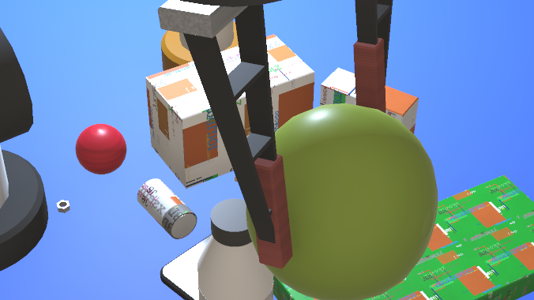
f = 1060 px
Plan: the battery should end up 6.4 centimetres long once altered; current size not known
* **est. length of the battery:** 5.6 centimetres
